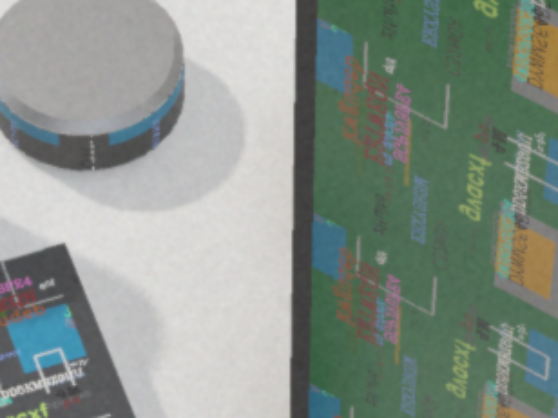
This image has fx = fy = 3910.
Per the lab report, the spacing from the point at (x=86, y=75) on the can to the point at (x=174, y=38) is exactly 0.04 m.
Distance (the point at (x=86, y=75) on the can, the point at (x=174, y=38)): 0.04 m
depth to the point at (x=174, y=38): 1.57 m
